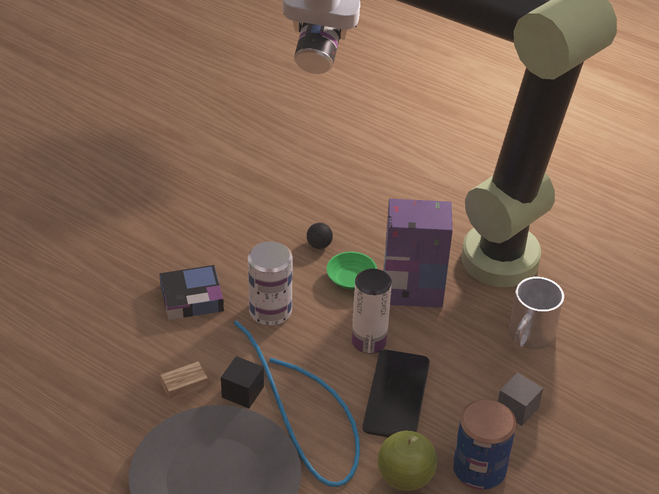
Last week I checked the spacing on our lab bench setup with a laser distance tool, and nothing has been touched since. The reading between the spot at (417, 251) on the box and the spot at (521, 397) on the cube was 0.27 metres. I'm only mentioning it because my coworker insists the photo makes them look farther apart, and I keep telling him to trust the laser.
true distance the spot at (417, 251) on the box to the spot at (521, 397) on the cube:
0.27 metres
